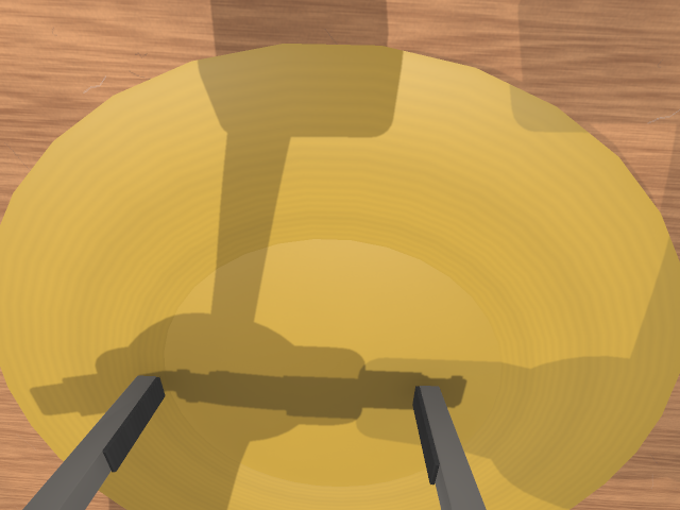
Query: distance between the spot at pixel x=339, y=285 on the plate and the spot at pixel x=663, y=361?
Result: Measured point to point, the spot at pixel x=339, y=285 on the plate and the spot at pixel x=663, y=361 are 10.9 centimeters apart.
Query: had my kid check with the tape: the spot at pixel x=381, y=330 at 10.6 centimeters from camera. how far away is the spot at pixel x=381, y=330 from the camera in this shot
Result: The spot at pixel x=381, y=330 is at a depth of 10.6 centimeters.
